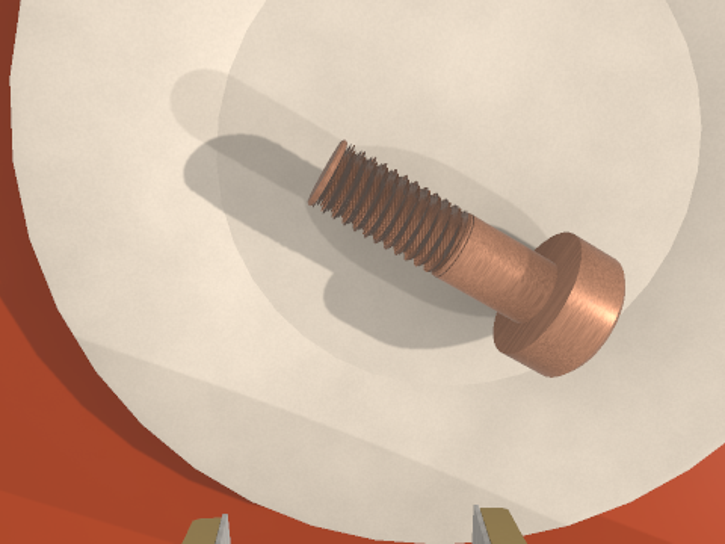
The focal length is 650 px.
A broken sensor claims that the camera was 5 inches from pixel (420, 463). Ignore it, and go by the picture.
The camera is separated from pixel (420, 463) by 8 inches.
